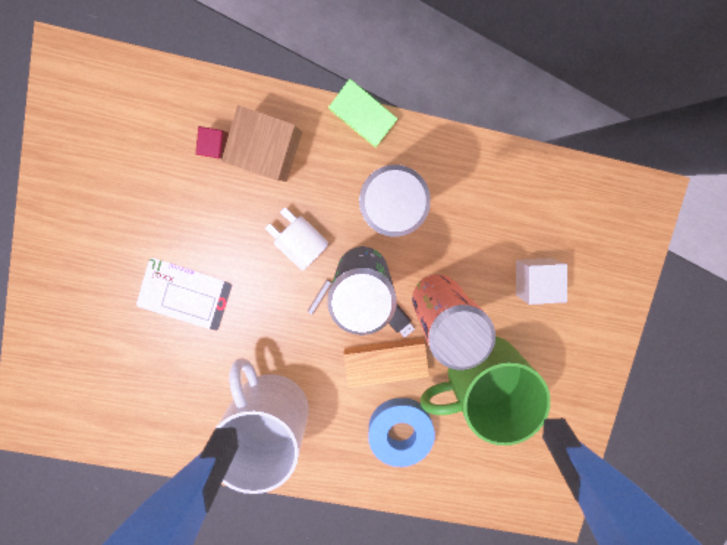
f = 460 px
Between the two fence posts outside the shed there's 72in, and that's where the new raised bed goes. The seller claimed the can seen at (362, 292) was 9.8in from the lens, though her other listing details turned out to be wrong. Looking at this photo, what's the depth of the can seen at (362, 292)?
13.6in.

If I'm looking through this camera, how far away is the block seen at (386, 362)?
18.8in.

